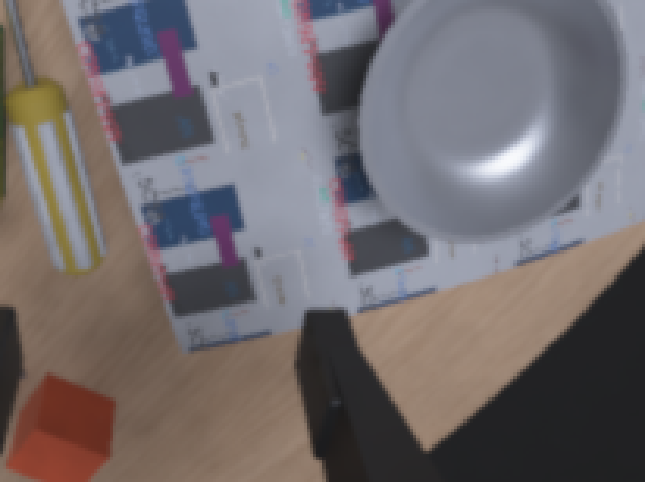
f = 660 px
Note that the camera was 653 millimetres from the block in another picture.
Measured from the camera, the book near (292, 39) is 179 millimetres away.
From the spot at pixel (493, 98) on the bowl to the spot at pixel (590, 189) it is 63 millimetres.
